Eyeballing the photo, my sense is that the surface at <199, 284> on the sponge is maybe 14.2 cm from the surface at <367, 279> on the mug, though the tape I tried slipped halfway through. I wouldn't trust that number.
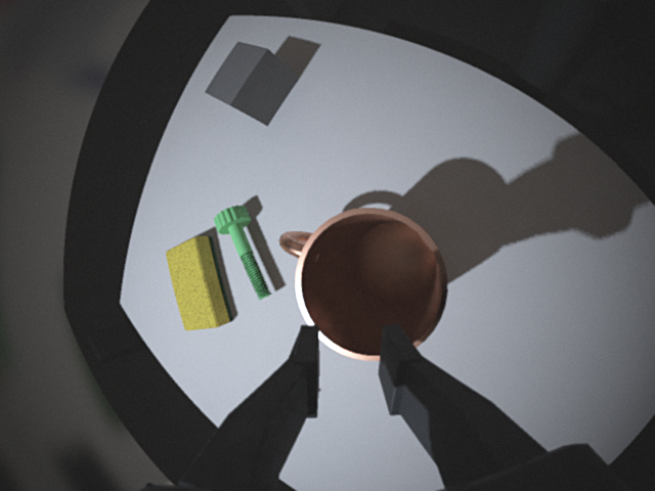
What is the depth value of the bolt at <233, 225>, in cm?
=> Approximately 26.6 cm.
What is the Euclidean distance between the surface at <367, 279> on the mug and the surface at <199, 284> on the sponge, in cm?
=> Approximately 19.5 cm.
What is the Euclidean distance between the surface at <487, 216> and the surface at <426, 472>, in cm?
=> Approximately 29.9 cm.
